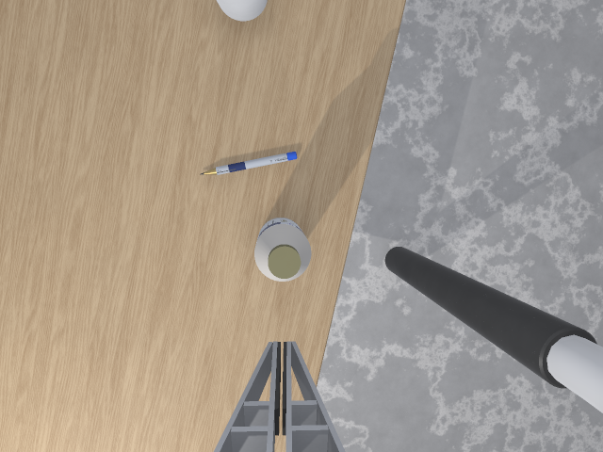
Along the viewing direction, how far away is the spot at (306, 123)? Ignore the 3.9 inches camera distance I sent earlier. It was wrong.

18.2 inches.

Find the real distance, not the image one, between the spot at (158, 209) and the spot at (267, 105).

7.5 inches.

